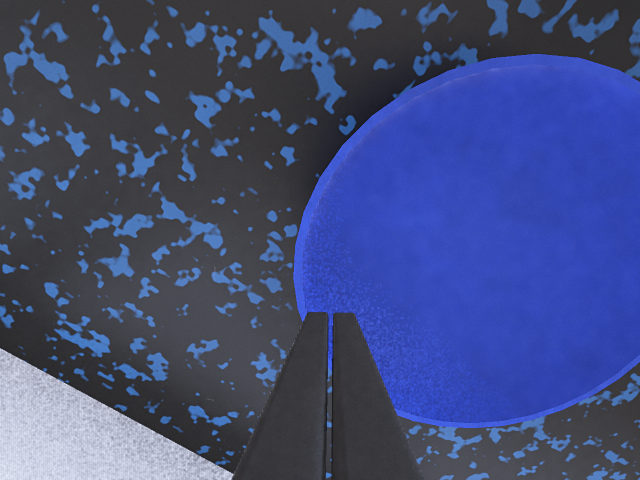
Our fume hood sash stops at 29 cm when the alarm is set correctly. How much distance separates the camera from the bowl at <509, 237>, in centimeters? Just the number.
19.8

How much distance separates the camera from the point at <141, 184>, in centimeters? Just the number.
19.5

